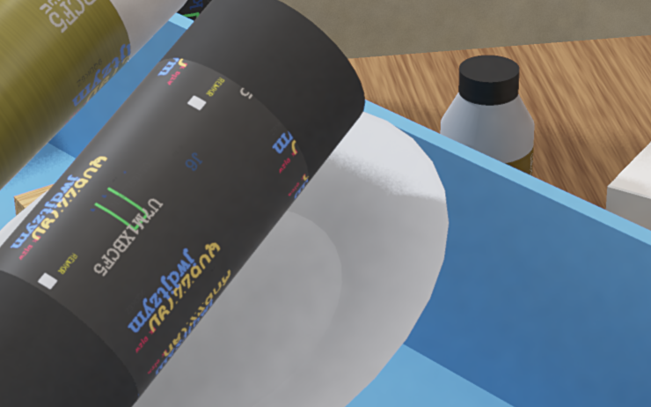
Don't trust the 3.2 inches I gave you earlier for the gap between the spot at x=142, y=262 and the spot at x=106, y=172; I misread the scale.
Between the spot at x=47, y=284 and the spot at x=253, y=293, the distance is 5.1 inches.
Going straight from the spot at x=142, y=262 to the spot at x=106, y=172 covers 1.5 inches.
